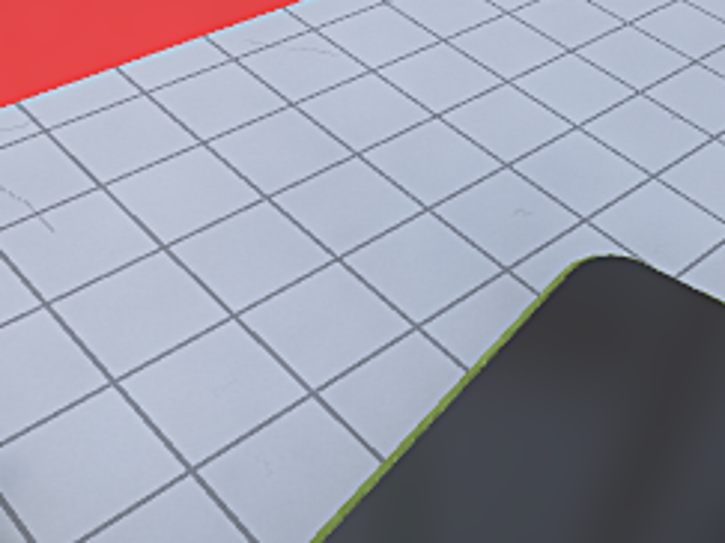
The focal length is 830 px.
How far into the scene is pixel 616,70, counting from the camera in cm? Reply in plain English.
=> Roughly 18.9cm.
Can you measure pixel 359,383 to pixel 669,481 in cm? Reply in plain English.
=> approx 4.9cm
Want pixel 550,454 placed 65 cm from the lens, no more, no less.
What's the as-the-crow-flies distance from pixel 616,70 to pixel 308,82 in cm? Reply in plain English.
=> The distance is about 6.8cm.
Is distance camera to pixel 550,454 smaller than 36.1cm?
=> yes
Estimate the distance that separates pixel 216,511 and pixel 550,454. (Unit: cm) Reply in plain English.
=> That's roughly 4.6cm.
